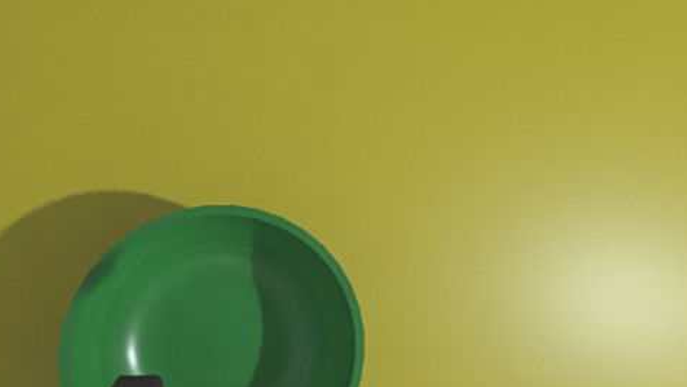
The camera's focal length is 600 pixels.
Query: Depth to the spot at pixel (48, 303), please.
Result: 19.6 cm
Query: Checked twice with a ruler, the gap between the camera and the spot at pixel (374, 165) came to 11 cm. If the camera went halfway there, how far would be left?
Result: 5.5 cm
